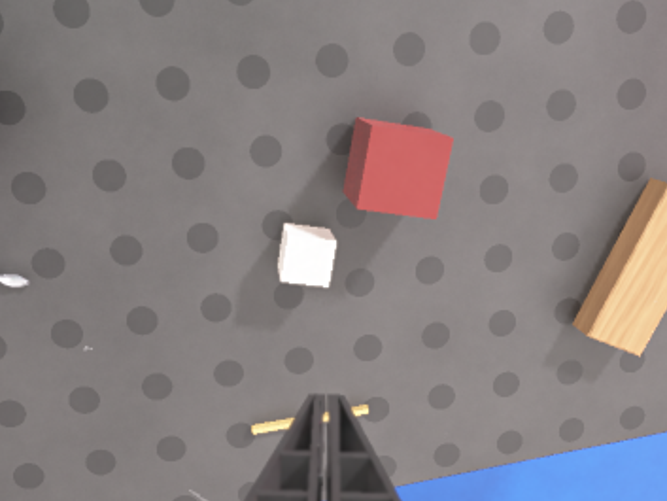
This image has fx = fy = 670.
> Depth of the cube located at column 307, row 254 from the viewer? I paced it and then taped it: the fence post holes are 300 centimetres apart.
28.1 centimetres
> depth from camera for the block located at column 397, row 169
26.4 centimetres
